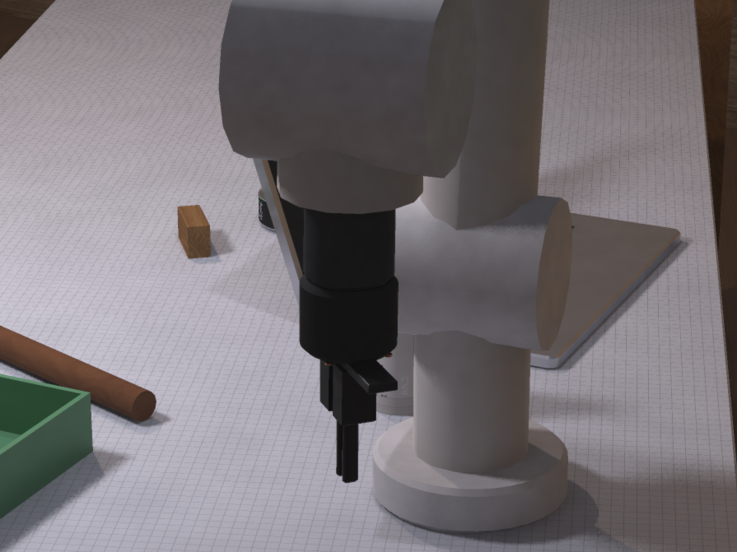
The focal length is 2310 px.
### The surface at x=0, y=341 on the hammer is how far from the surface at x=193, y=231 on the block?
0.9 ft.

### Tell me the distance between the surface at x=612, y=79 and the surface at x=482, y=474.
3.7 ft.

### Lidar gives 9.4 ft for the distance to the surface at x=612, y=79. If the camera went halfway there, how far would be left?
4.7 ft.

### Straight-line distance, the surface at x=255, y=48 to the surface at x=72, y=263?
3.2 ft.

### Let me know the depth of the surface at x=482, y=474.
5.7 ft.

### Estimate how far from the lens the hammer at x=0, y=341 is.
6.7 ft.

